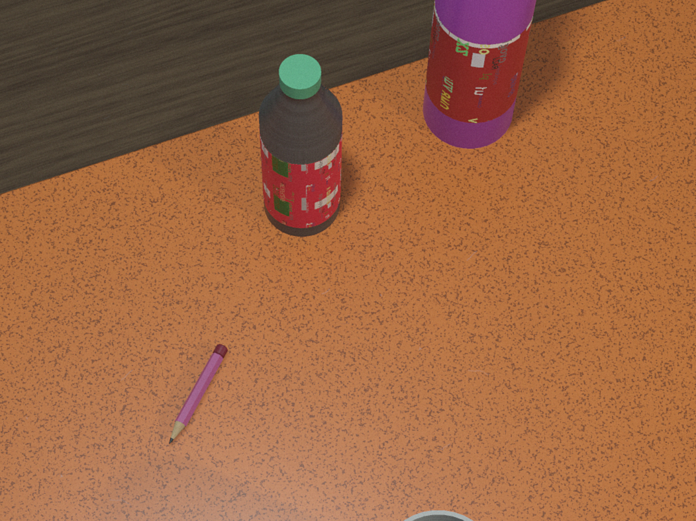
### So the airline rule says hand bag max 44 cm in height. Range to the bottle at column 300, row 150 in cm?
116.7

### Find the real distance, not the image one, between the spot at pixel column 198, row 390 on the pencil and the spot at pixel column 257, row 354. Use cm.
5.7

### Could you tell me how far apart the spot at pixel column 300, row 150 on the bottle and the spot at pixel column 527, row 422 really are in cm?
27.2

